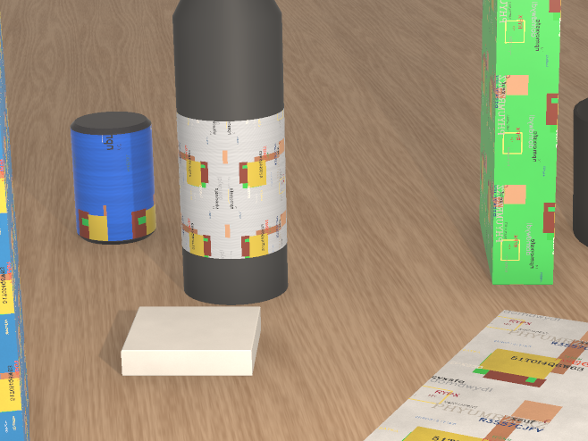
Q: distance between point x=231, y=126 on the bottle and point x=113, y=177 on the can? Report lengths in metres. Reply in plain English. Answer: About 0.21 m, straight-line.
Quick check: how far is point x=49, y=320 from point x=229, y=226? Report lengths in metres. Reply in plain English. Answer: Just about 0.16 m.
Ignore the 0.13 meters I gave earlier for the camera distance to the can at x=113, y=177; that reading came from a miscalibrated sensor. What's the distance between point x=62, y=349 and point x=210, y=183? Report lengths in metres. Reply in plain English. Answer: I'd say 0.18 m.
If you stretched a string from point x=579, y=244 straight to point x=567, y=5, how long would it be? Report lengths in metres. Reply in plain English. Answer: Around 1.26 m, point to point.
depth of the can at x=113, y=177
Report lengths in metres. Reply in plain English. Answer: That's 1.43 m.
